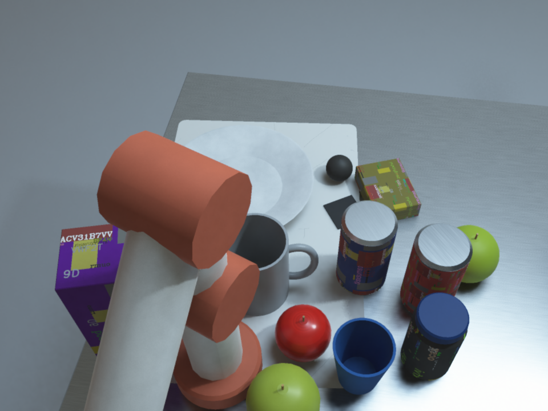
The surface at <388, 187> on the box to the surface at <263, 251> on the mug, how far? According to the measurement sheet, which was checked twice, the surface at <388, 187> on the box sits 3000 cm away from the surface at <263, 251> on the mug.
About 20.5 cm, going by the photo. Is 3000 cm a typo?
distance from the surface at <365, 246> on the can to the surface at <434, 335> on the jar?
12.5 cm
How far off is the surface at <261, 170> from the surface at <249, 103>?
15.5 cm
